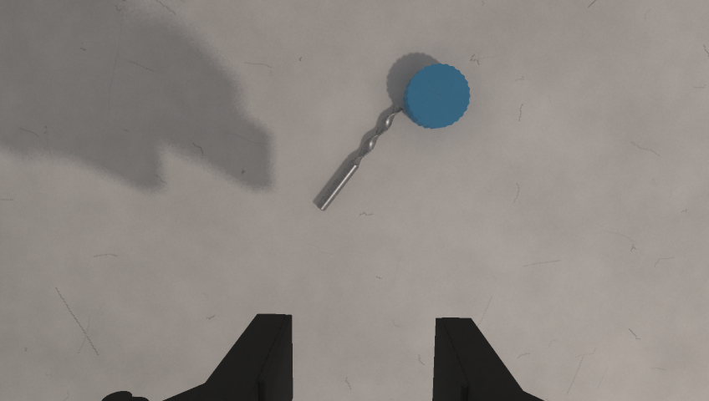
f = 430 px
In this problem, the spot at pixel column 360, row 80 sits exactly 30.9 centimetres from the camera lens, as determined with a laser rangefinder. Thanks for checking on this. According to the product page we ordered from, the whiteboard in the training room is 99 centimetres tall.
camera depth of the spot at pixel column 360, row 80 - 30.9 centimetres
